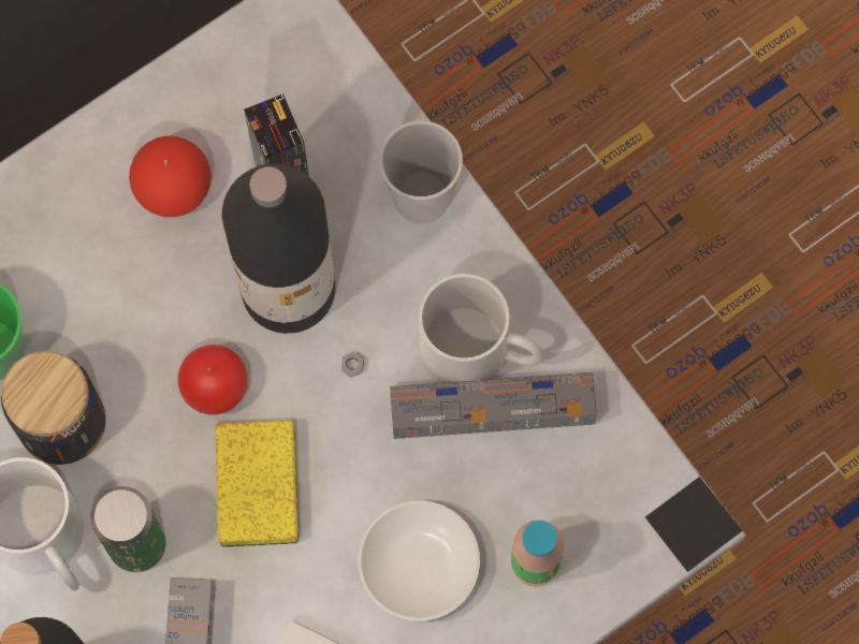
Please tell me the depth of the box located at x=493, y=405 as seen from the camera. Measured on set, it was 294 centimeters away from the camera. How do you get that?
Depth ≈ 294.0 cm (as stated)
No estimate is needed, so the answer is 294.0 cm.
